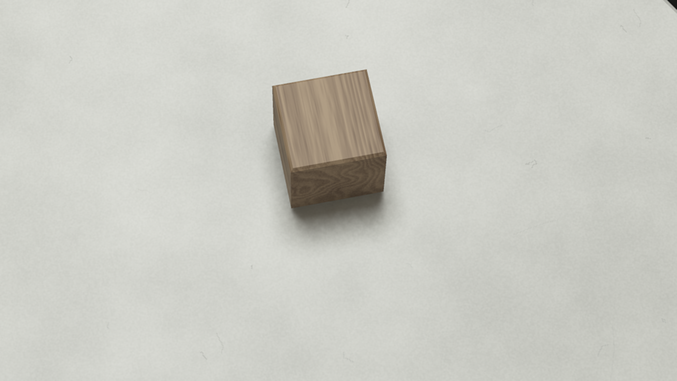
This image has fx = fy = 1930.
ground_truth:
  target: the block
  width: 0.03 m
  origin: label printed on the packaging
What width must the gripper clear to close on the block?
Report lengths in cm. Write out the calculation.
True size = 3.0 cm (from the question)
So the width is 3.0 cm.
